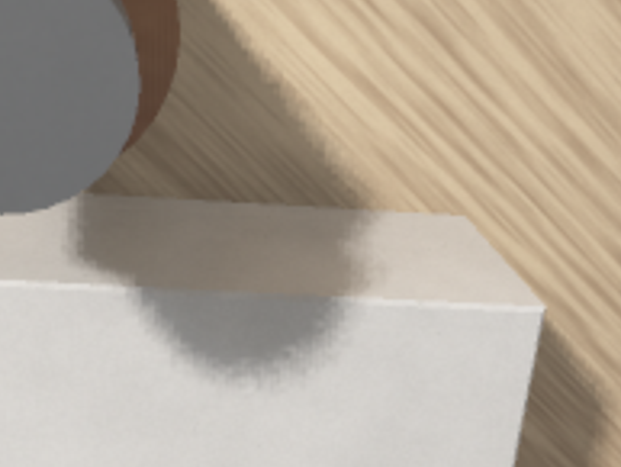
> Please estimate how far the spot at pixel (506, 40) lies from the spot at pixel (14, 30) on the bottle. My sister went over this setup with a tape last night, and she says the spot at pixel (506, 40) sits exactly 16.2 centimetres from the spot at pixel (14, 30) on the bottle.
16.2 centimetres.
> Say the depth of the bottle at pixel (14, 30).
15.1 centimetres.
